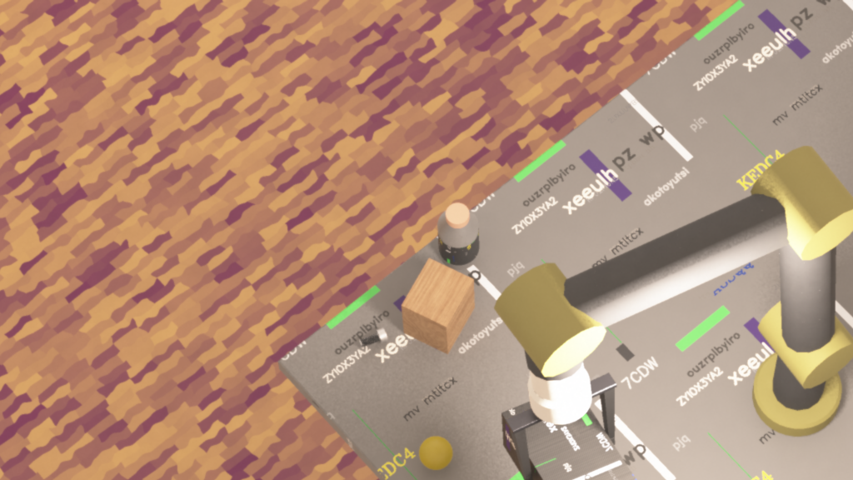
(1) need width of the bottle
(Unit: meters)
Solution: 0.05 m
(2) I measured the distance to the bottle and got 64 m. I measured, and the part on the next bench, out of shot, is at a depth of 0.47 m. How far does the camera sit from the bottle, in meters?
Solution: Roughly 4.04 m. The 64 m figure must have the wrong number or unit.
